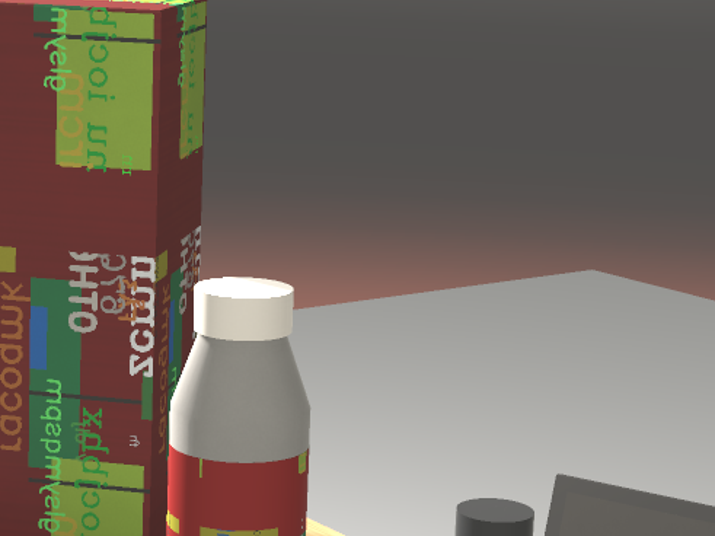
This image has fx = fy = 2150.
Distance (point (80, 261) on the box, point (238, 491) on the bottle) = 14 cm
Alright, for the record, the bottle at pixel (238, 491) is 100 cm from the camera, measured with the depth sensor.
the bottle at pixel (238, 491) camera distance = 100 cm
